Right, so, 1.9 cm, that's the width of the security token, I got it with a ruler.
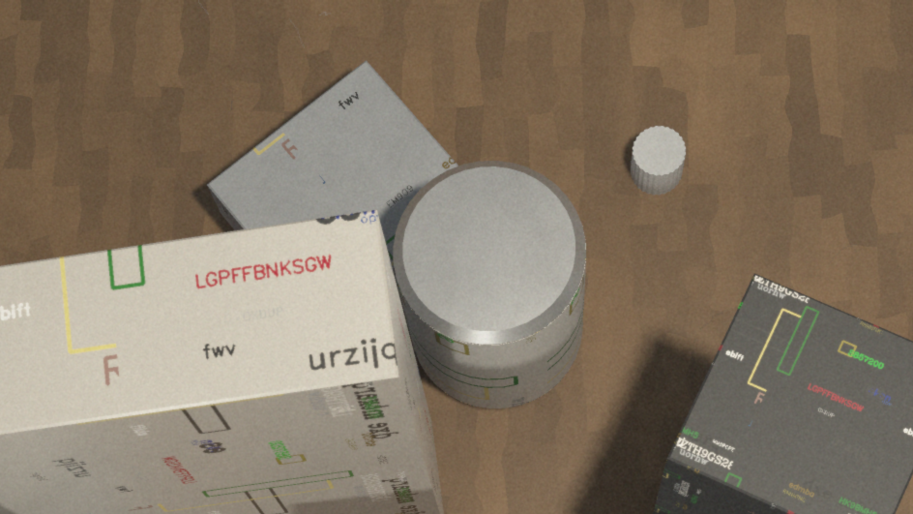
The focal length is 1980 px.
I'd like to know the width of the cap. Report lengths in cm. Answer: 2.2 cm
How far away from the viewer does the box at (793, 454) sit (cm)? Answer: 64.4 cm
